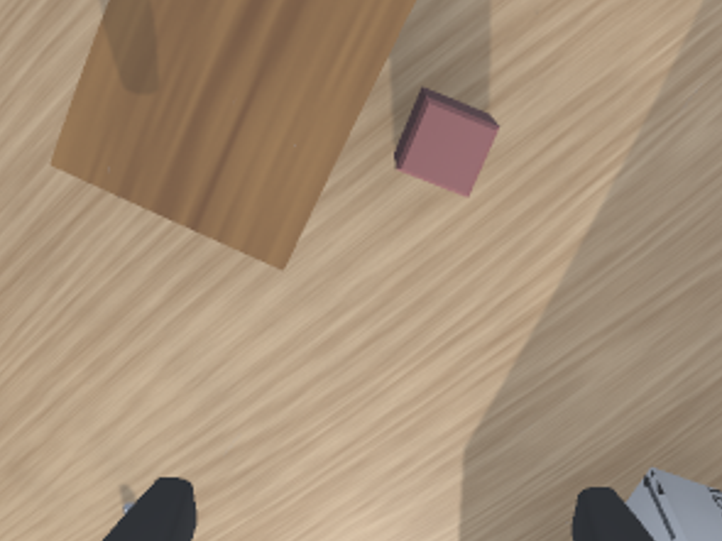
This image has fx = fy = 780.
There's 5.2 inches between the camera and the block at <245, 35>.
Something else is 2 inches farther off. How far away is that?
7.2 inches
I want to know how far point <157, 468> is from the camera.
8.8 inches
